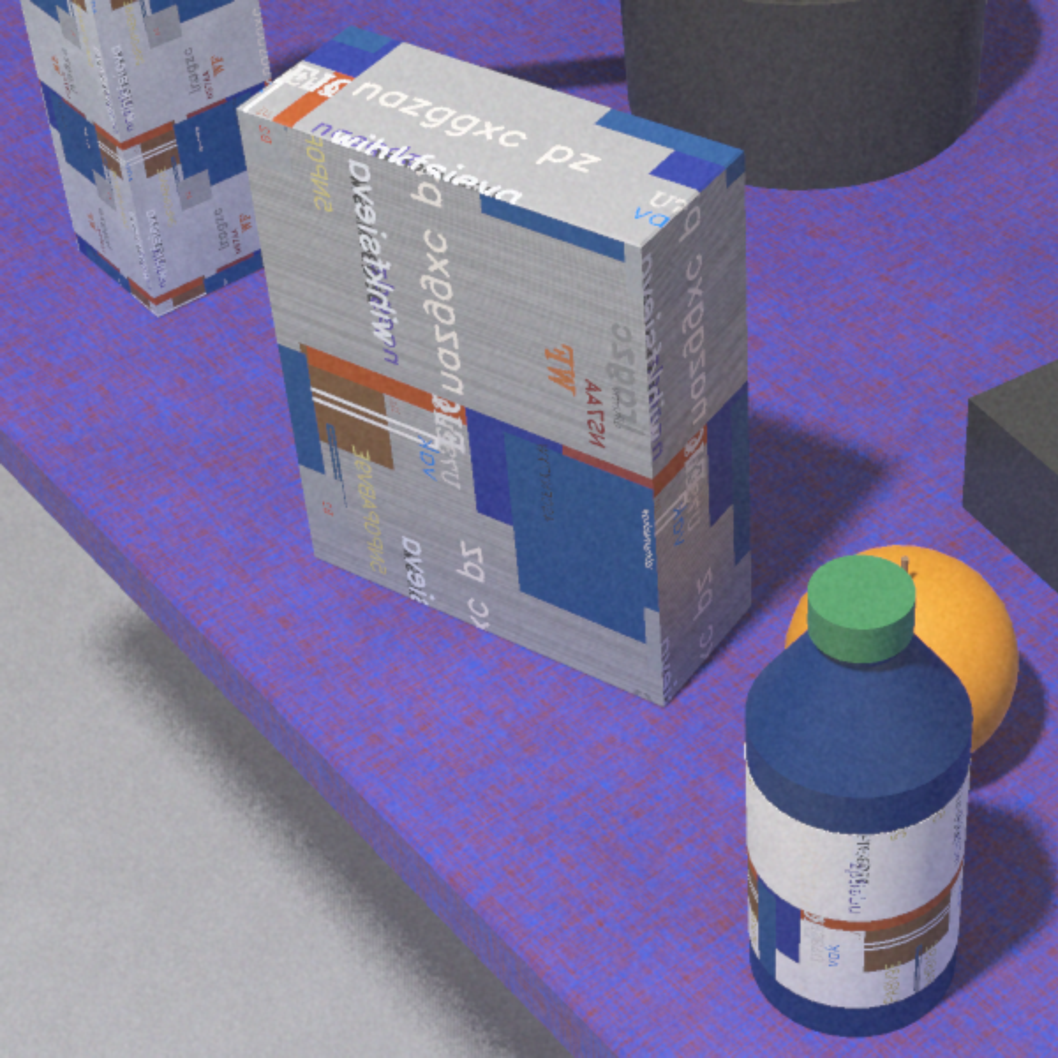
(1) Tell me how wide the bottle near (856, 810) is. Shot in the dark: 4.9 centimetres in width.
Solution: ~6.4 centimetres
